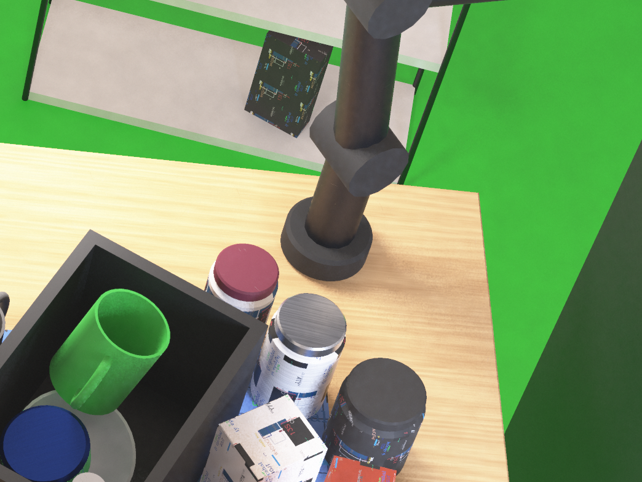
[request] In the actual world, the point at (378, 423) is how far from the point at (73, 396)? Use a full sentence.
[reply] The point at (378, 423) and the point at (73, 396) are 0.3 m apart.
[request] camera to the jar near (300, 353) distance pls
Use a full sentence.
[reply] The camera is separated from the jar near (300, 353) by 2.7 m.
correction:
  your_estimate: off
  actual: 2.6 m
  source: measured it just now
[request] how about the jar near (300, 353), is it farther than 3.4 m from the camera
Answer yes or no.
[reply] no
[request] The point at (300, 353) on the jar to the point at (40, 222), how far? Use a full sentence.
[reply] The distance from the point at (300, 353) on the jar to the point at (40, 222) is 0.3 m.
